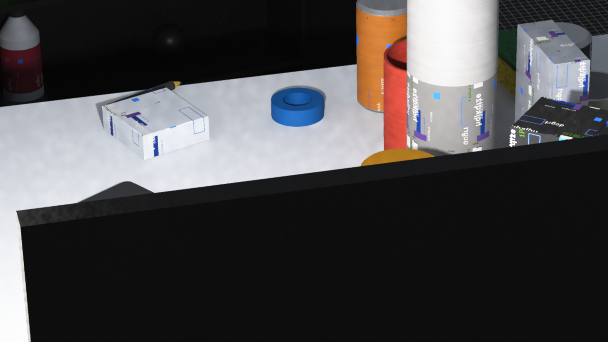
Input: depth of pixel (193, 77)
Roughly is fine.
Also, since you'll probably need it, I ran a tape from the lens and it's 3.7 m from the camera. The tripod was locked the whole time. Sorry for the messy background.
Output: 3.7 m
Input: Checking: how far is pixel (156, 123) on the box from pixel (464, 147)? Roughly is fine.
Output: ~0.4 m
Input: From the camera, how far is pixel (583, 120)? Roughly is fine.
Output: ~2 m
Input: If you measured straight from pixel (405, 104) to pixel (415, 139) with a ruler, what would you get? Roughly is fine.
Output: ~0.1 m
